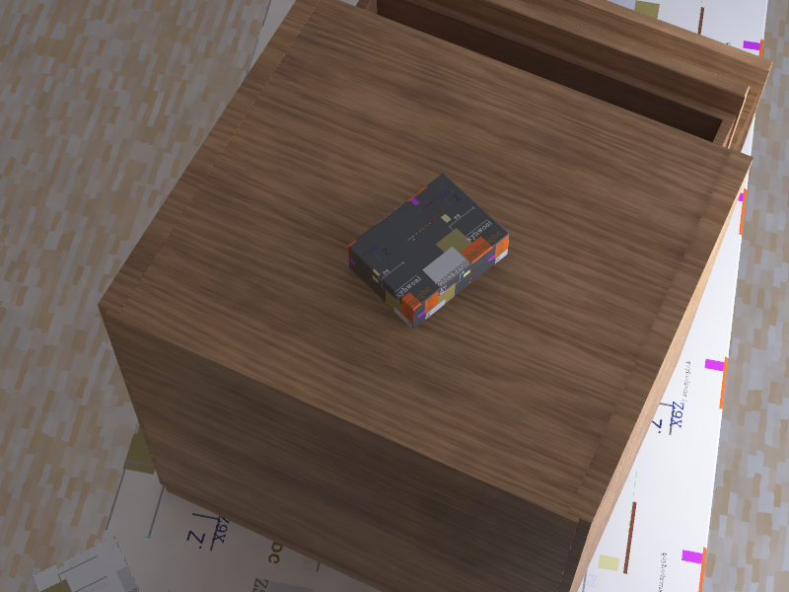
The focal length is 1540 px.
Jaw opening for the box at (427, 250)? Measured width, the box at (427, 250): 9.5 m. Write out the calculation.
9.5 m can't be right, so I'll go by the picture.
Distance from the camera ≈ 108.0 cm
Edges: (375, 291), (480, 207)
Apparent size = √((480 − 375)² + (291 − 207)²) = 134 px
Physical size = distance from the camera × apparent size / focal length = 108.0 × 134 / 1540 = 9.4 cm
